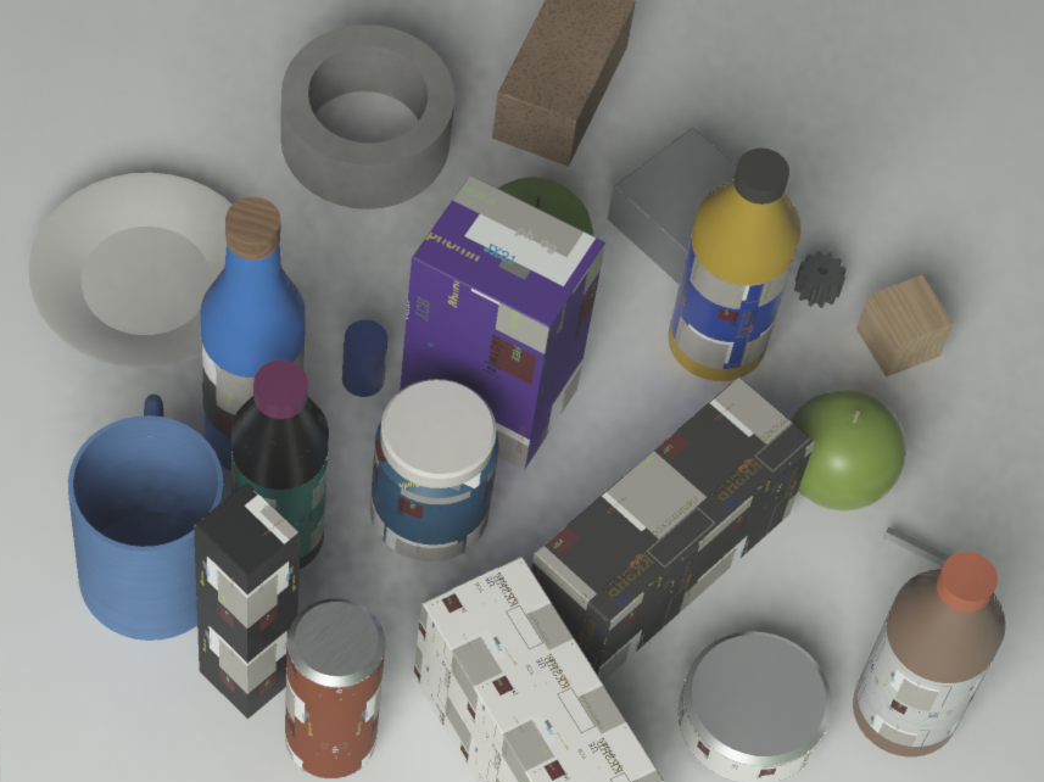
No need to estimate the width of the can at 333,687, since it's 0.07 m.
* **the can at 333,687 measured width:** 0.07 m
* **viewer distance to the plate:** 2.48 m
